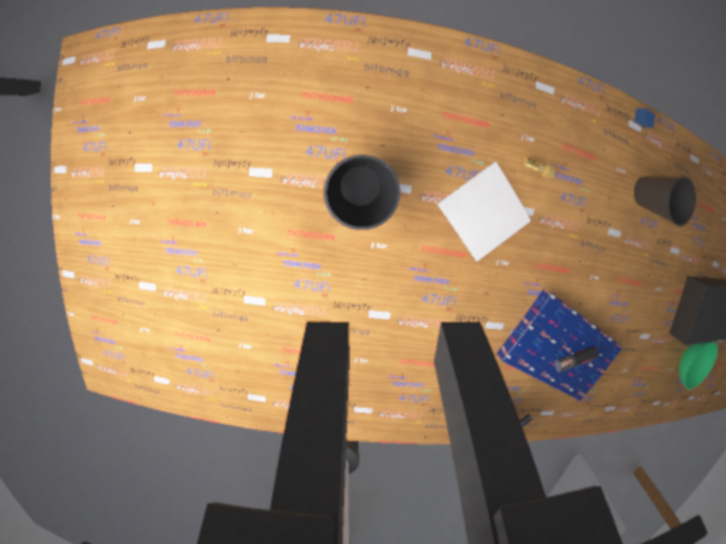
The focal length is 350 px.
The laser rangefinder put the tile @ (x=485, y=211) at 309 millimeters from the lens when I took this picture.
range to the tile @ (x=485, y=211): 309 millimeters.
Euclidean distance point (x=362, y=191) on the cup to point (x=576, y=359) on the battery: 291 millimeters.
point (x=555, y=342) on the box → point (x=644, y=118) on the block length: 266 millimeters.
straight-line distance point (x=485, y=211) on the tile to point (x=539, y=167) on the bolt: 67 millimeters.
